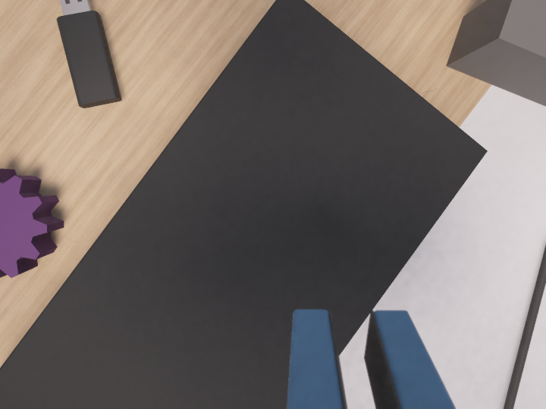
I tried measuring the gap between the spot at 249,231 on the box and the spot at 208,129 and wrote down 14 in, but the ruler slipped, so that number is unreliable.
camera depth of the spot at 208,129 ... 6.6 in.
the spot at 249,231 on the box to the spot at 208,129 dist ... 1.7 in.
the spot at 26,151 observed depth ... 7.7 in.
